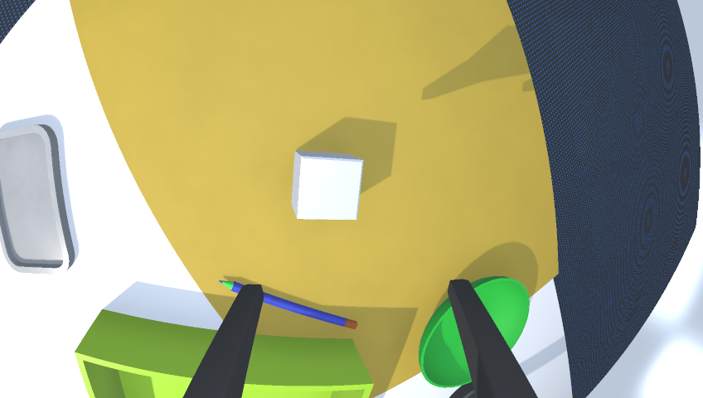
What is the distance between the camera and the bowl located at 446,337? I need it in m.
~0.32 m.
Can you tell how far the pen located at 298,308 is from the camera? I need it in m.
~0.255 m.
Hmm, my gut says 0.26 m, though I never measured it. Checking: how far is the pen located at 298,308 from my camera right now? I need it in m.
~0.255 m.
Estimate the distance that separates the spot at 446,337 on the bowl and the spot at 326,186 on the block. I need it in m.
~0.236 m.
